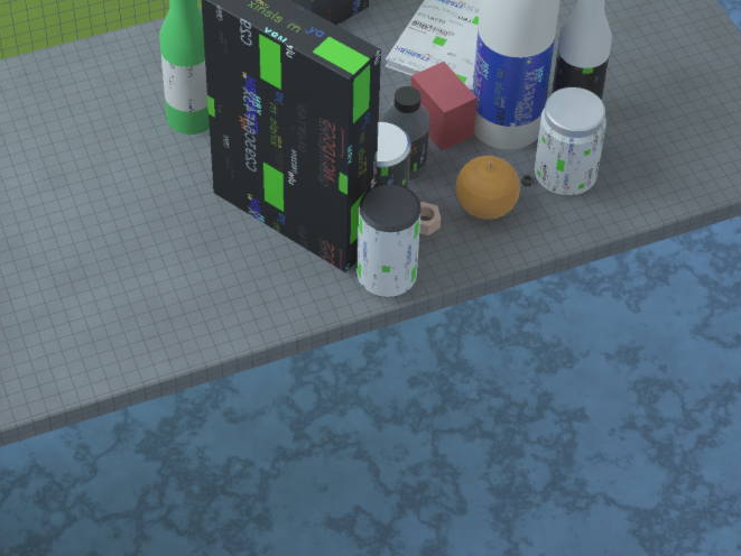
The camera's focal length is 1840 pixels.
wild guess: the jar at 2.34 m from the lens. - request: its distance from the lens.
Approx. 2.06 m
